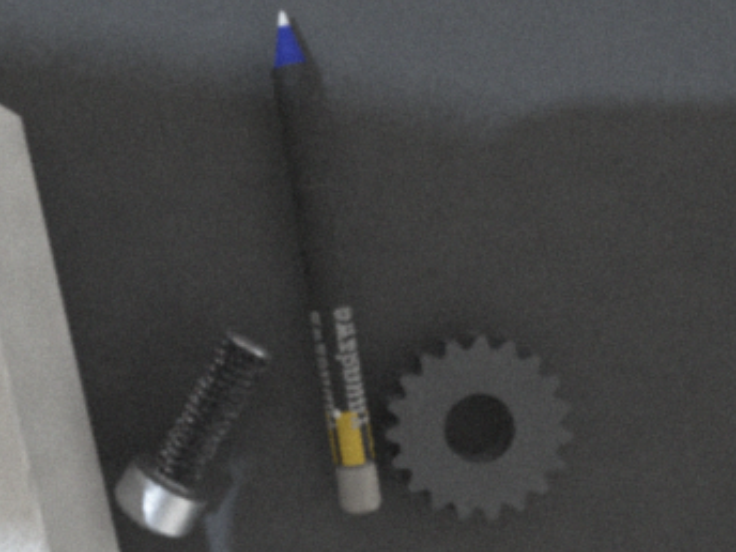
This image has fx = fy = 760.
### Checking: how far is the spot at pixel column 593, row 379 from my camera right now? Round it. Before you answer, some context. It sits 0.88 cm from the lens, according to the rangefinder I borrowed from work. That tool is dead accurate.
Roughly 18 cm. The 0.88 cm figure must have the wrong number or unit.

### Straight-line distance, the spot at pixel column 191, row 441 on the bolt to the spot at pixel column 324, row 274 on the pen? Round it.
~4 cm

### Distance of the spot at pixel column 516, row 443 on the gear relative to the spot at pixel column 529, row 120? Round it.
~7 cm

